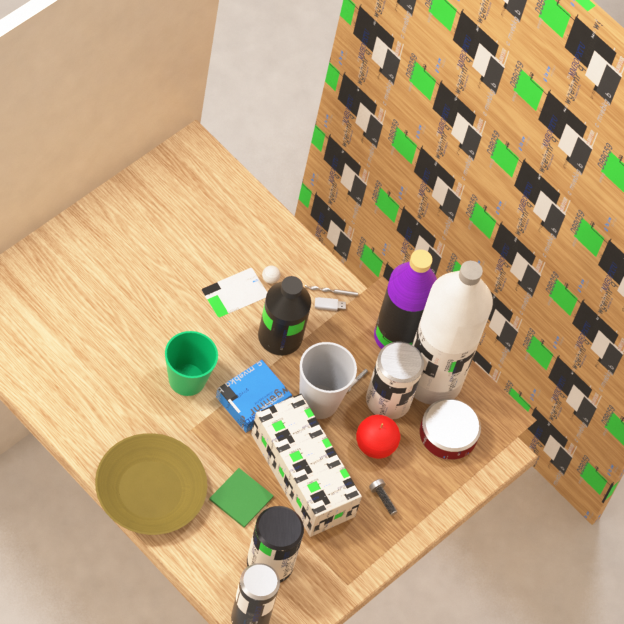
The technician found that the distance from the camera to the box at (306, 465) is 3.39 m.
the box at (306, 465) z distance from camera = 3.39 m
